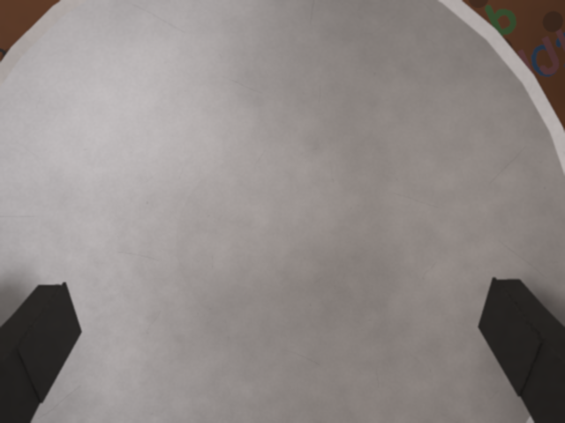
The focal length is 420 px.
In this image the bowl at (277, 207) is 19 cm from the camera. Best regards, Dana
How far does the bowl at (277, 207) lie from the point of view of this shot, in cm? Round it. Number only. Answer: 19
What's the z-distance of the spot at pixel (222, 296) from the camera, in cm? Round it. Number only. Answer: 19
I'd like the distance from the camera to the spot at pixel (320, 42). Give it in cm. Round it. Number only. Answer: 16
